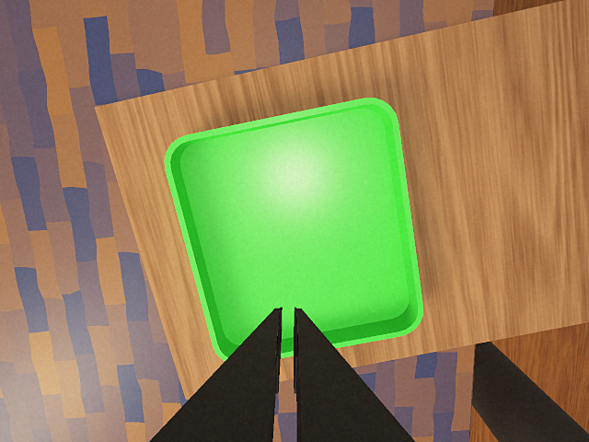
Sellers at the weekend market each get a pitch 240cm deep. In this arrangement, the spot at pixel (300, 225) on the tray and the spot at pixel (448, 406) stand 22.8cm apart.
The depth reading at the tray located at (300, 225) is 28.1cm.
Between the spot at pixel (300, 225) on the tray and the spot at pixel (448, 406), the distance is 22.8cm.
